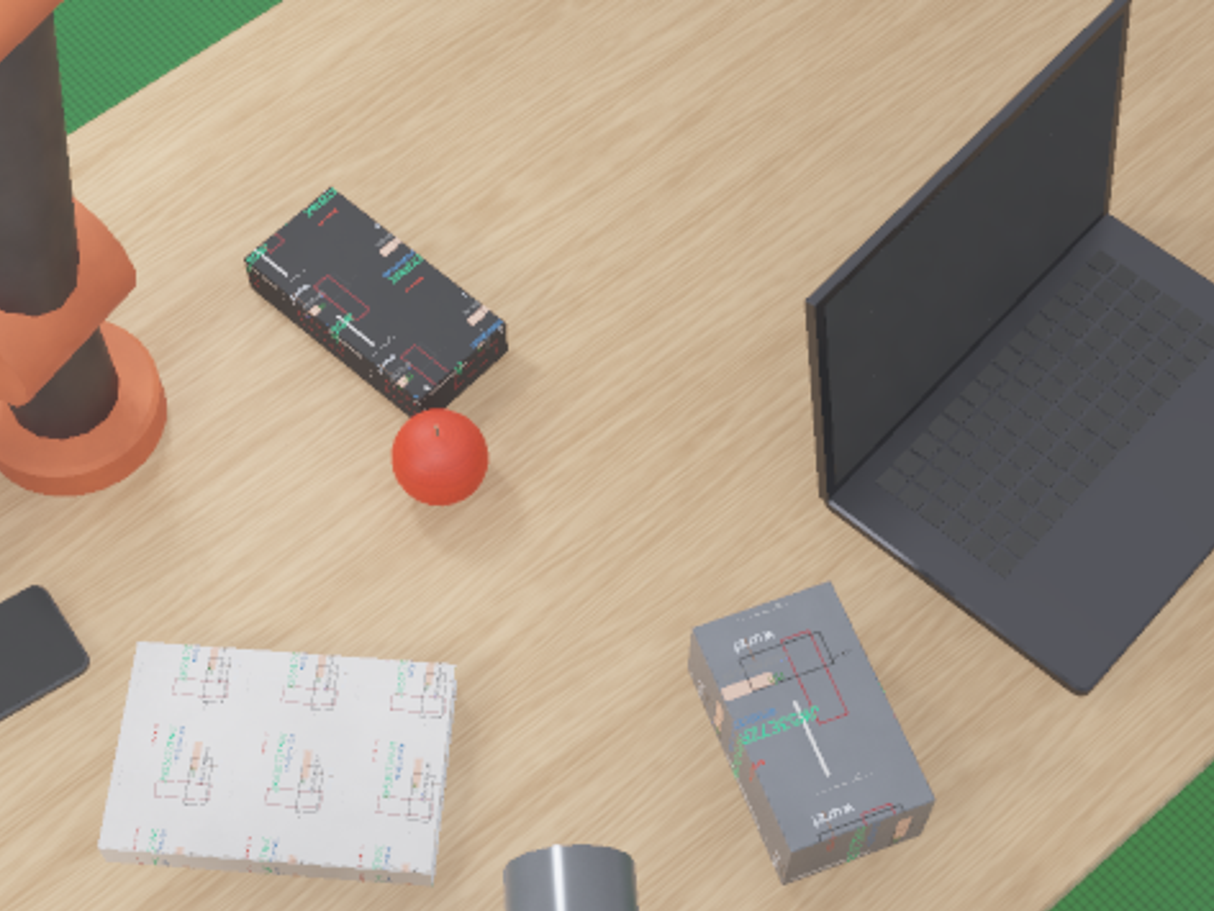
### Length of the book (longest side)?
Approximately 0.21 m

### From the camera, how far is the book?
Approximately 1.3 m

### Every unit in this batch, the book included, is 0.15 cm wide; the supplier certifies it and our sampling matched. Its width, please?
It looks closer to 0.15 m, so I'd double-check that 0.15 cm.

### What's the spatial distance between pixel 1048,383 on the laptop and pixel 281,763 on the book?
Approximately 0.6 m

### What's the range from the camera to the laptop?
Approximately 1.45 m

